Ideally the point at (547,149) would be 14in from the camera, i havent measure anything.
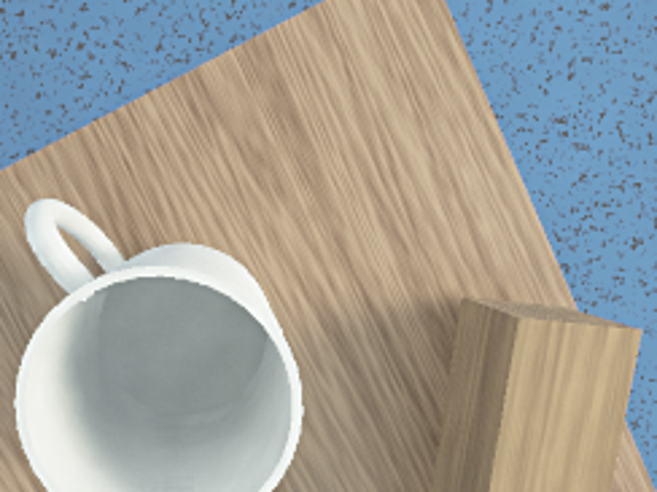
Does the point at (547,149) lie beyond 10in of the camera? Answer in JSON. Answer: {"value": true}
